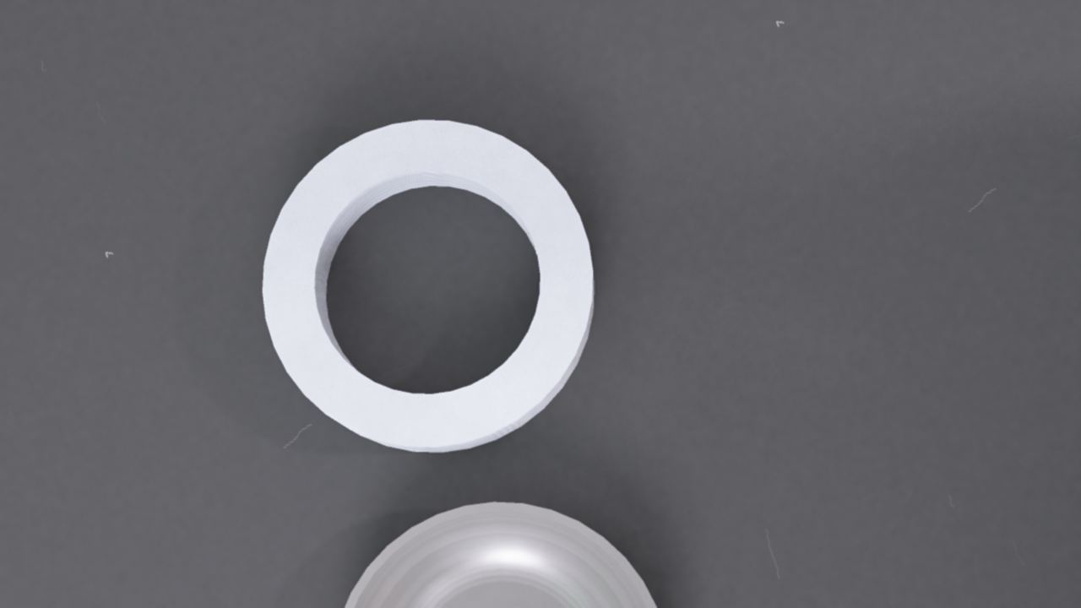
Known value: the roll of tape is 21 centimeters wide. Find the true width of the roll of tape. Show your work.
Physical span = 21.0 cm (given)
Answer: 21.0 cm
